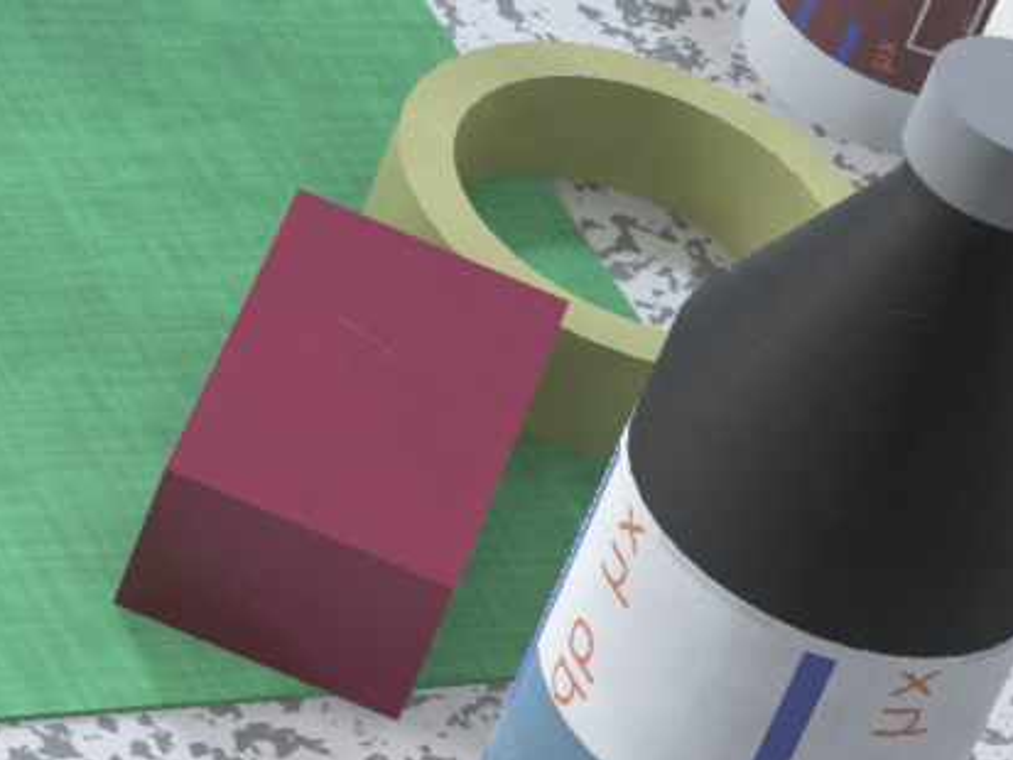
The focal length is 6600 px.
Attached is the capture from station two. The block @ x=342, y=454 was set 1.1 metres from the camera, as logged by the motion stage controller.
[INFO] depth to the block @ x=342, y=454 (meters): 1.1
